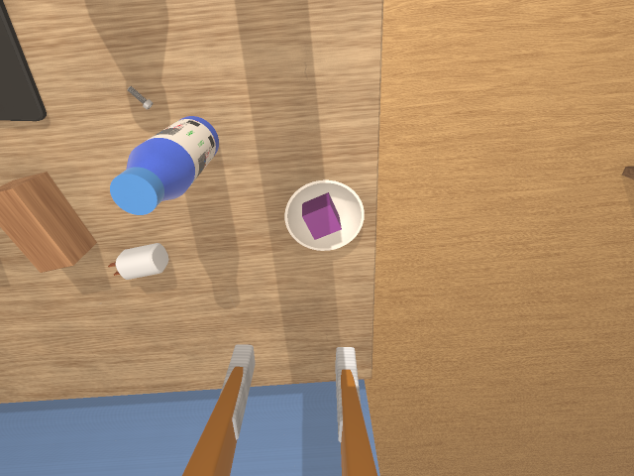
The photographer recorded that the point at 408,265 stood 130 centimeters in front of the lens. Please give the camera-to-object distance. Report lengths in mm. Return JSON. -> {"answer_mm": 1300}
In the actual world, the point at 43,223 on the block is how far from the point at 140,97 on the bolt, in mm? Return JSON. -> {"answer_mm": 167}
